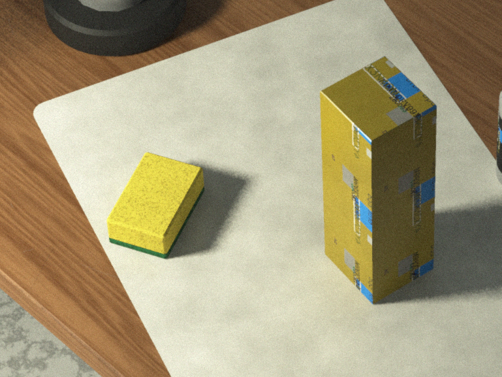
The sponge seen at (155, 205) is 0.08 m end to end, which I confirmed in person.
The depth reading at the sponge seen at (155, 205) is 1.88 m.
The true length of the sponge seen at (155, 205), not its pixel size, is 0.08 m.
